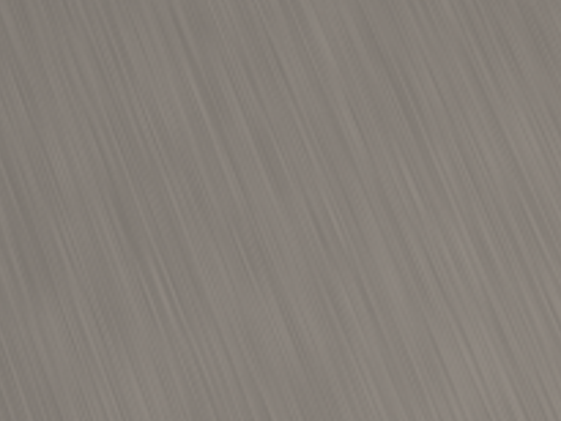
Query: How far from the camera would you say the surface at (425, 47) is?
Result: ~179 mm
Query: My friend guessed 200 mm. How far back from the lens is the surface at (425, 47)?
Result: ~179 mm
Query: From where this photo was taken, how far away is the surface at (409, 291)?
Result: ~170 mm
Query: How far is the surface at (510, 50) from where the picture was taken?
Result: ~176 mm
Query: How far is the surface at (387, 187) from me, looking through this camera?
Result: ~175 mm
